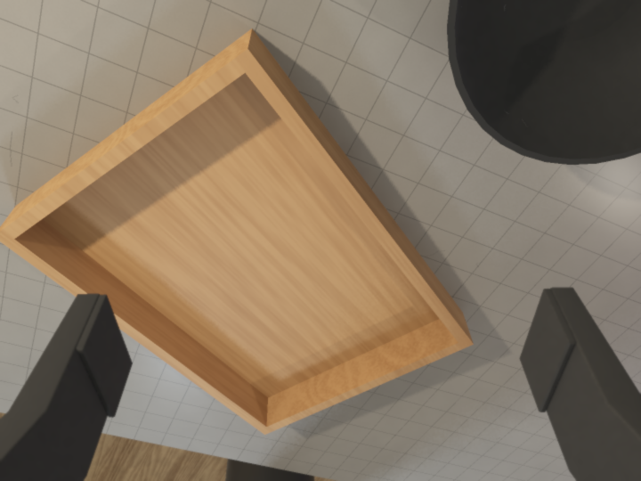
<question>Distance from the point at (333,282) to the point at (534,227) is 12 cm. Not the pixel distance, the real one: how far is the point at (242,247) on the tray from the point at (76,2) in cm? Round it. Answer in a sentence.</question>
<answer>The straight-line distance between the point at (242,247) on the tray and the point at (76,2) is 14 cm.</answer>
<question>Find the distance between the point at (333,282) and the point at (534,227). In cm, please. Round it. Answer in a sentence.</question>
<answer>The segment joining the point at (333,282) and the point at (534,227) has a length of 12 cm.</answer>
